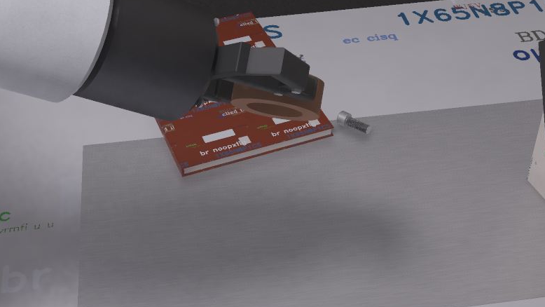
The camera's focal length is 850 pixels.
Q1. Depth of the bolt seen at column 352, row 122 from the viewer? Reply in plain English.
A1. The depth is 72.3 cm.

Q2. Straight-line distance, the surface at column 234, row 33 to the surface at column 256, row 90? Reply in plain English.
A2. It's about 38 cm.

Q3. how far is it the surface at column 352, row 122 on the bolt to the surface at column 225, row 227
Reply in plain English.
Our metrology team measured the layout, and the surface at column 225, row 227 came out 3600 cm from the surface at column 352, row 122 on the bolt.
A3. About 15.3 cm, going by the photo. Is 3600 cm a typo?

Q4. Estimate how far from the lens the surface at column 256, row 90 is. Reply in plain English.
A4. Approximately 45.4 cm.

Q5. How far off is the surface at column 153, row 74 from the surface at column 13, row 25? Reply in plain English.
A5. About 7.2 cm.

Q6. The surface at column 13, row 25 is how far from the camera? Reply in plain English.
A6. 35.5 cm, roughly.

